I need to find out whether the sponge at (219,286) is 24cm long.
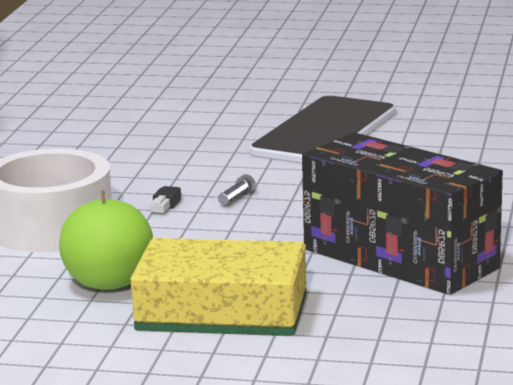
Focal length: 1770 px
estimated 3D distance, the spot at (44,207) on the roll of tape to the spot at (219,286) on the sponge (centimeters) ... 20.4
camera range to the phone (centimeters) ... 155.7
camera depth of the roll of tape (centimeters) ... 132.3
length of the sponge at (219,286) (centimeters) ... 12
